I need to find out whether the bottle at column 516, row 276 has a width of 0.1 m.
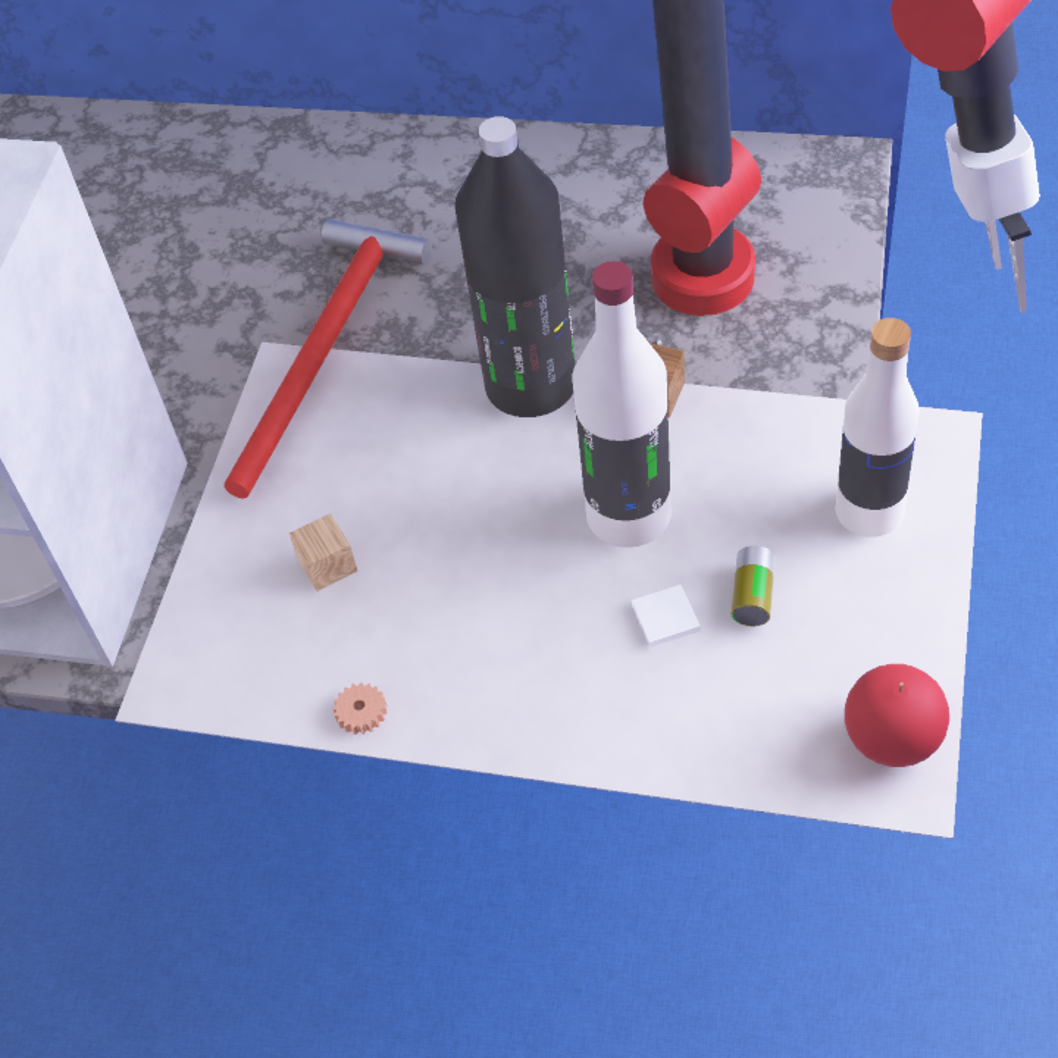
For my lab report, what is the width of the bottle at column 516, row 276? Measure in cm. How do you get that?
Depth ≈ 148.9 cm
Edge pixels: (466, 271), (564, 261)
Size in the image = √((564 - 466)² + (271 - 261)²) = 99 px
Focal length ≈ 1740 px
True size = depth · size in the image / focal length = 148.9 · 99 / 1740 = 8.5 cm
